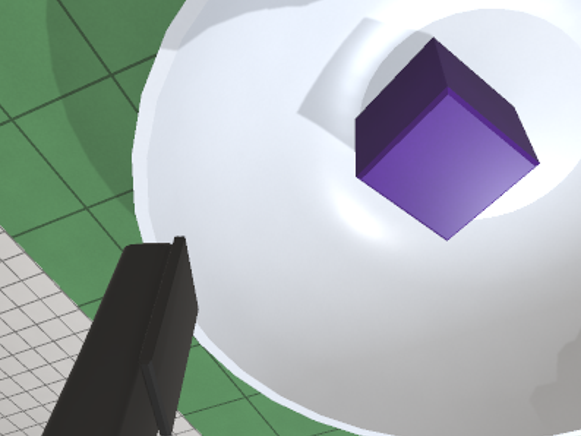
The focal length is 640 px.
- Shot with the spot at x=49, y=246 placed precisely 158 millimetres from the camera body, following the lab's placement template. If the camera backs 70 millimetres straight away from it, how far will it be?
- 228 millimetres
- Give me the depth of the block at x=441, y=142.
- 104 millimetres
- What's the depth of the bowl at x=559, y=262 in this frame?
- 139 millimetres
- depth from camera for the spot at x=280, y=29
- 106 millimetres
